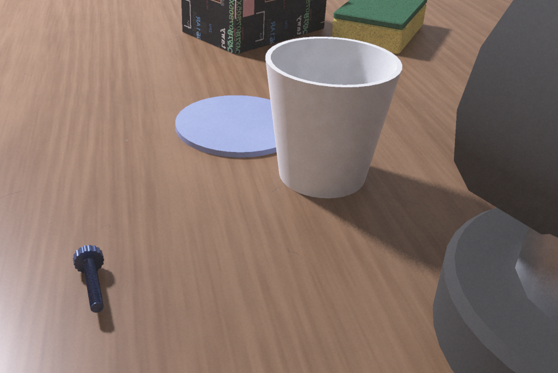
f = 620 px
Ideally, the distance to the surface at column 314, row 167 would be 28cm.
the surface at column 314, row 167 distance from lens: 36.1cm.
